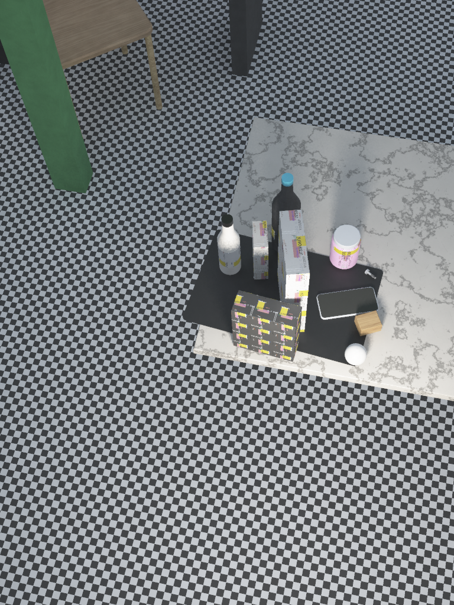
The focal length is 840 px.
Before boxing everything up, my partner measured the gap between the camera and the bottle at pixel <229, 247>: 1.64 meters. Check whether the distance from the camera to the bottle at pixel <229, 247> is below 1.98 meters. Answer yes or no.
yes

